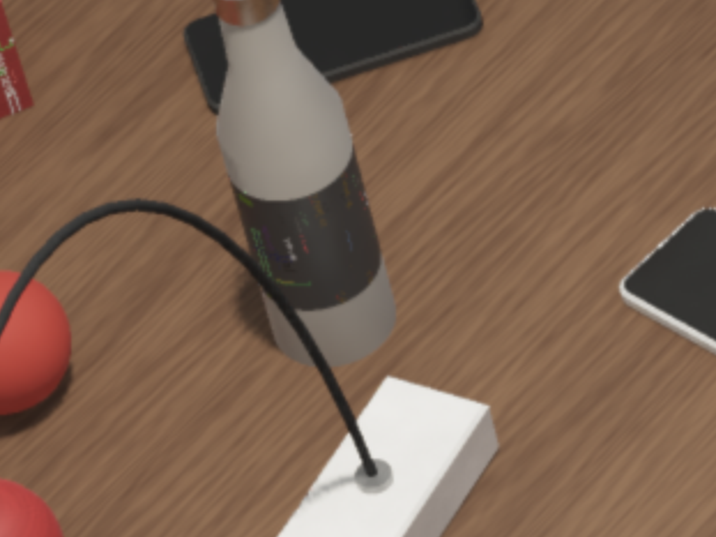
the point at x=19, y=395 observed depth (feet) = 10
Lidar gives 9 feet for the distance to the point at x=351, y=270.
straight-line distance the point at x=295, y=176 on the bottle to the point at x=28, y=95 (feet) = 1
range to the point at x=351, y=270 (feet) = 9
